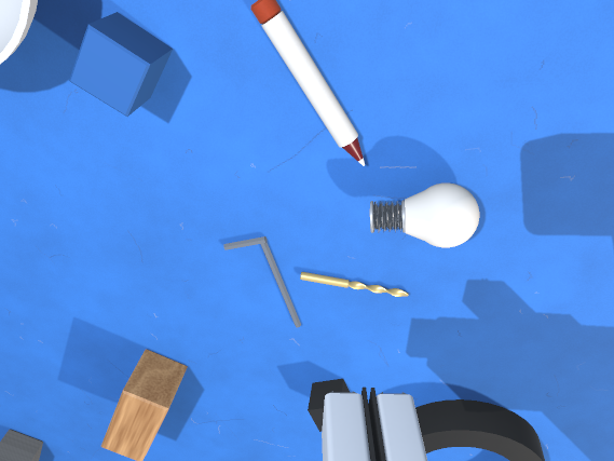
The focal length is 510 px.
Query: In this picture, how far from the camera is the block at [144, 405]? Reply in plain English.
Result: The camera sees the block at [144, 405] at a depth of 334 mm.
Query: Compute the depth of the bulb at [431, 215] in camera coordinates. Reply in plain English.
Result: The bulb at [431, 215] sits 238 mm from the camera.
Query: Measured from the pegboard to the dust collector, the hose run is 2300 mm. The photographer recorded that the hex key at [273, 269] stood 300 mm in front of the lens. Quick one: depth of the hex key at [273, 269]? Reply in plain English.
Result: The camera is separated from the hex key at [273, 269] by 300 mm.
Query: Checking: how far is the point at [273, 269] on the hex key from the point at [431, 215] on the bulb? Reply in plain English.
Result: The 3D distance between the point at [273, 269] on the hex key and the point at [431, 215] on the bulb comes to 104 mm.
